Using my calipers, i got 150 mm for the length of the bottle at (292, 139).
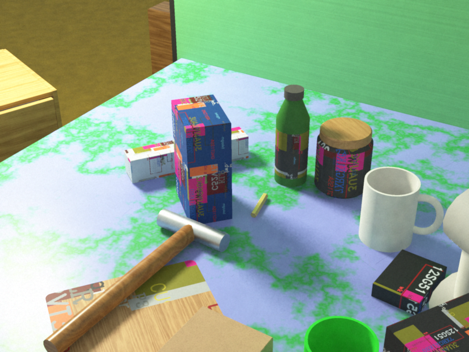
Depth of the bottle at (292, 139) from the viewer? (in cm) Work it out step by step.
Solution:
Real size ≈ 15.0 cm (given)
Endpoints: (290, 186), (294, 84)
Size in the image = √((294 - 290)² + (186 - 84)²) = 102 px
Focal length ≈ 710 px
Distance = focal length · real size / size in the image = 710 · 15.0 / 102 = 104.4 cm
